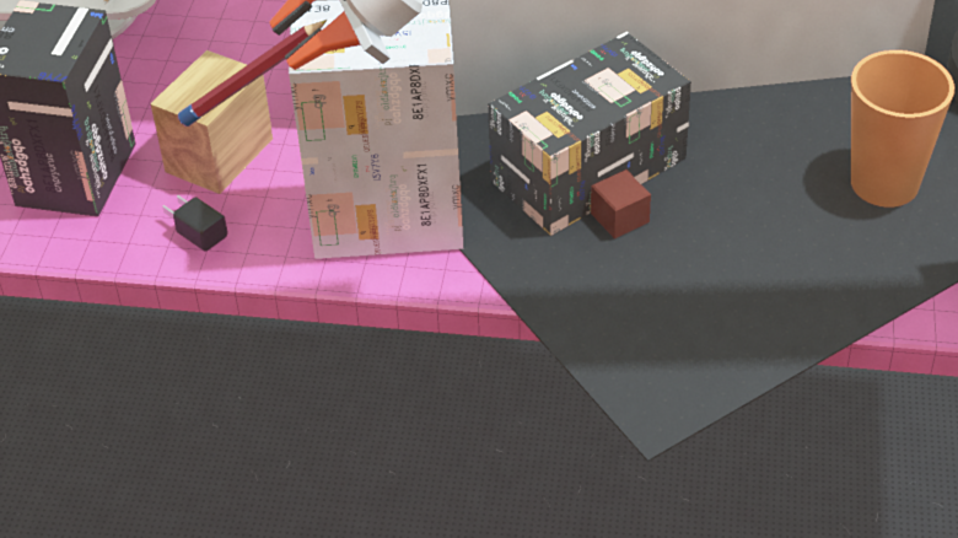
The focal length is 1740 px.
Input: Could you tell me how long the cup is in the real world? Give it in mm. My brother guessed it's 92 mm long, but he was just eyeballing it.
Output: I'd put the cup at 107 mm.
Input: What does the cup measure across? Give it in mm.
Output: Approximately 59 mm.
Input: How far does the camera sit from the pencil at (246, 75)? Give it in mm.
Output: 932 mm, roughly.
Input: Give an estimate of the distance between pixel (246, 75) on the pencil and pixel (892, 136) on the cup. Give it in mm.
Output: Roughly 449 mm.
